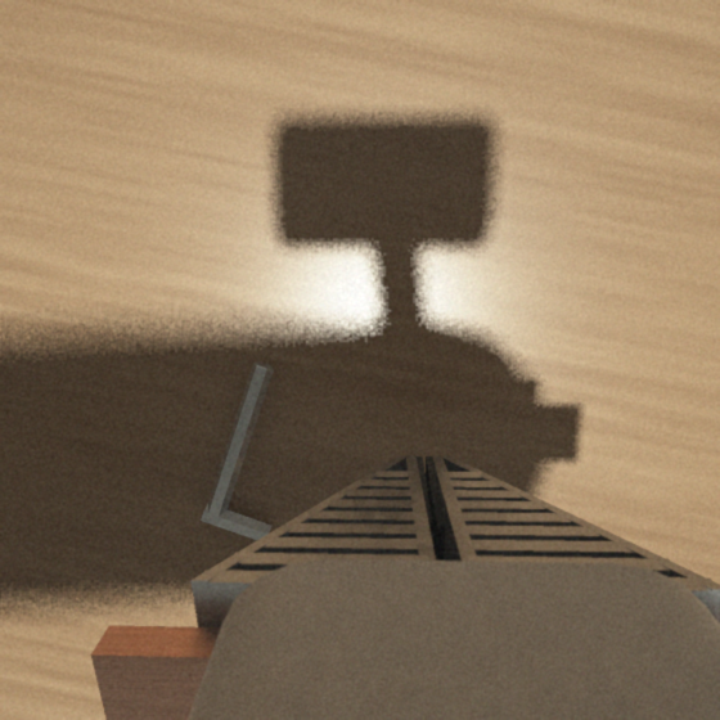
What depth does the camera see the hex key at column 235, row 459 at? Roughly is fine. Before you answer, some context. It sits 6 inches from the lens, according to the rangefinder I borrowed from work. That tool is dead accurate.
That's 6 inches.
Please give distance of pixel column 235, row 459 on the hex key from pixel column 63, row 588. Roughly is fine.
I get 3 inches.
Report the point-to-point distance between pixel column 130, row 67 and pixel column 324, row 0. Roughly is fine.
Straight line: 2 inches.
